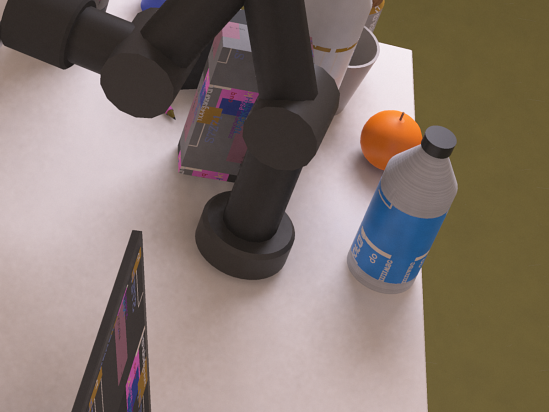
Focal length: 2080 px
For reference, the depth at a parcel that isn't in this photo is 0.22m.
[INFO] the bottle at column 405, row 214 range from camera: 1.91m
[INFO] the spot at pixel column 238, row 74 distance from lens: 1.93m
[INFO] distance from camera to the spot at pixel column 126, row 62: 1.79m
